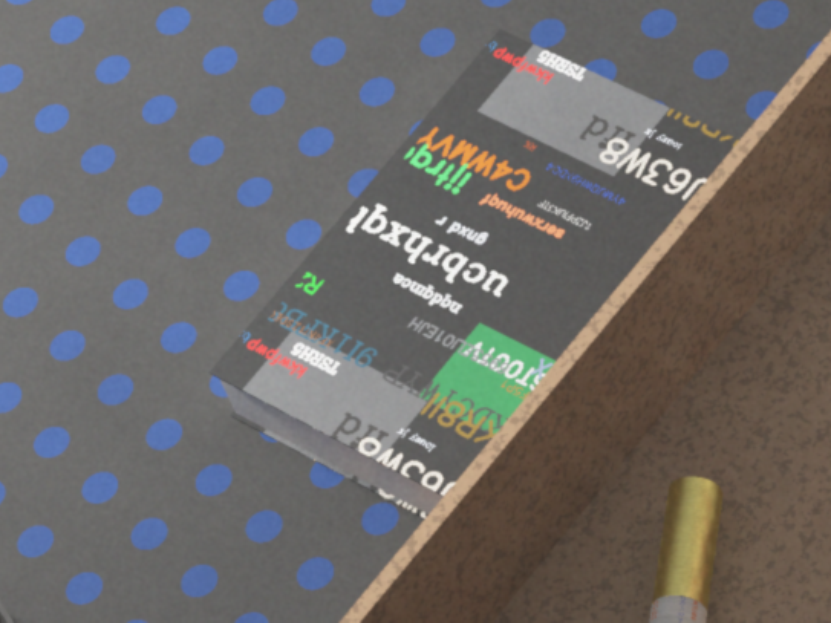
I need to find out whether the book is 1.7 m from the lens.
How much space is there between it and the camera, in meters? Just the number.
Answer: 2.3
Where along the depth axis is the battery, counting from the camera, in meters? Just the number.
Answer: 2.2
